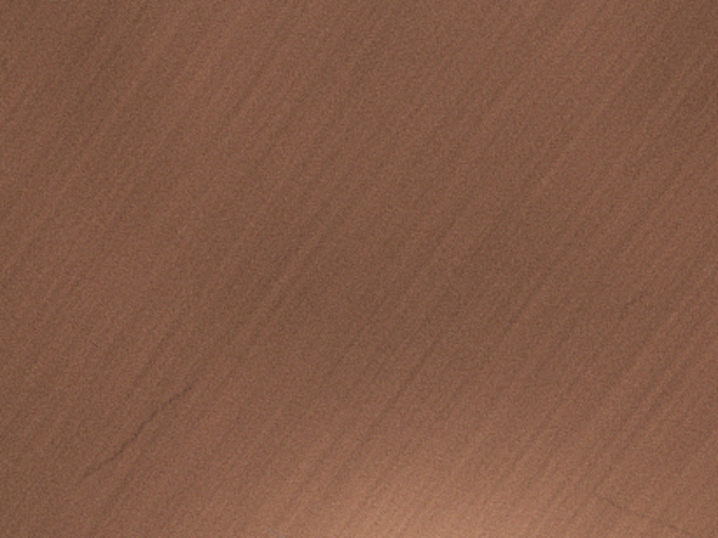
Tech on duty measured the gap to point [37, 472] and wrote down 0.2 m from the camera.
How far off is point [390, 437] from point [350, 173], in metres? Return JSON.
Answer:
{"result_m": 0.061}
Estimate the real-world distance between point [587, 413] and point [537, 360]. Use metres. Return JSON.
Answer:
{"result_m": 0.017}
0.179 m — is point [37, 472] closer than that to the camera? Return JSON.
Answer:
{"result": false}
